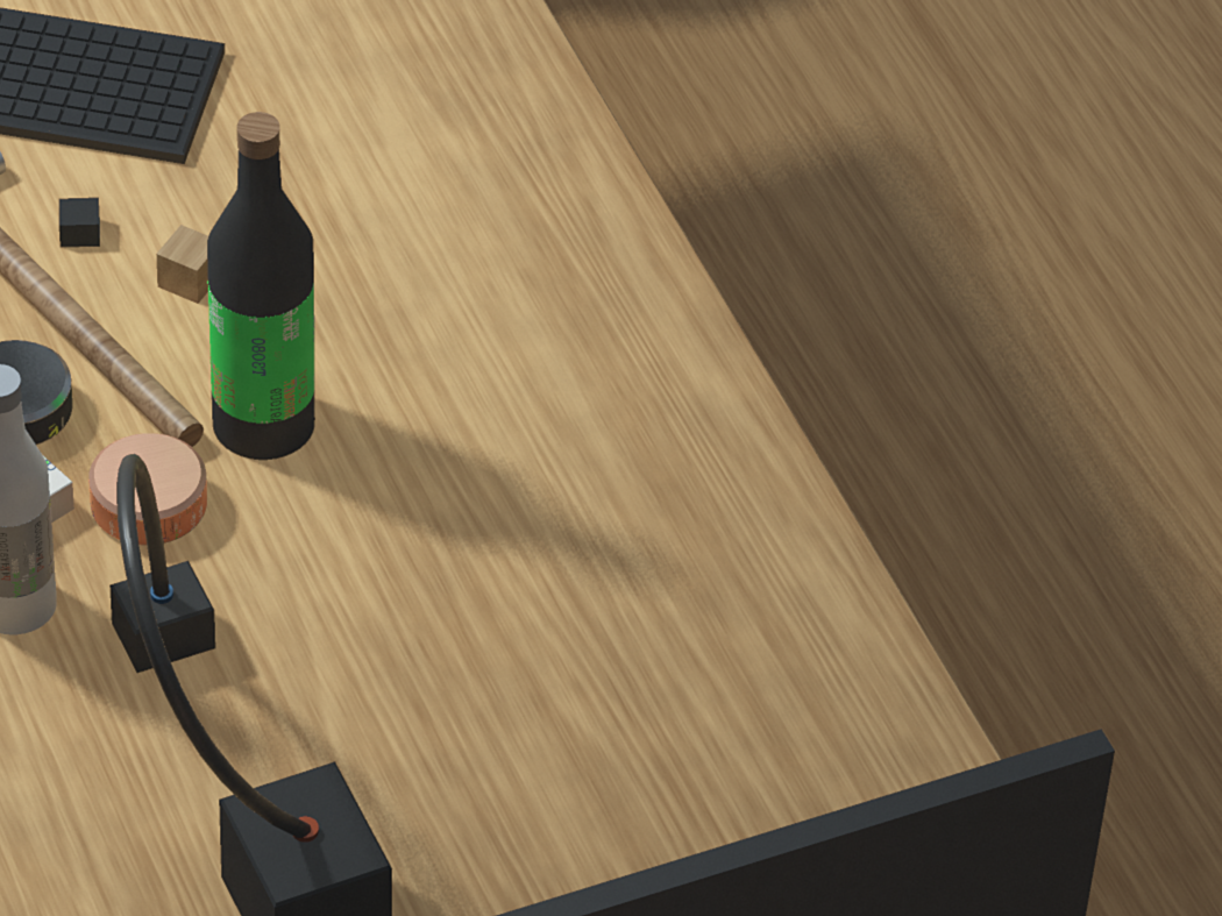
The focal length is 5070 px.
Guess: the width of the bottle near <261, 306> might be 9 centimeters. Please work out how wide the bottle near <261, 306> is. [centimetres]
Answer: 7 centimeters.
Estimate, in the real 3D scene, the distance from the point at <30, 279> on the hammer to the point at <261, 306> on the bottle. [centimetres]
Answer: 28 centimeters.
